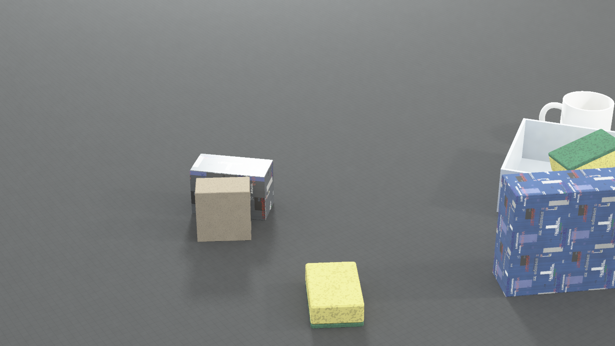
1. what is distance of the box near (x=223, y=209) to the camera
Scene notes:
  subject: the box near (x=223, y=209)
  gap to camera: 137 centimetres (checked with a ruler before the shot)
137 centimetres
